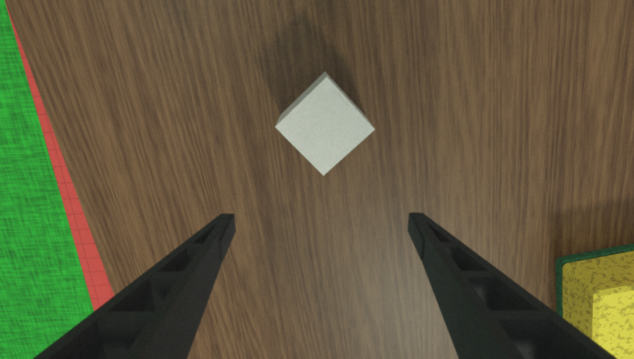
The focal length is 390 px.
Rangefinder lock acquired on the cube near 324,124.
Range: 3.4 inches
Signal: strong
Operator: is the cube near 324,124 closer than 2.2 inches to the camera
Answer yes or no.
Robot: no
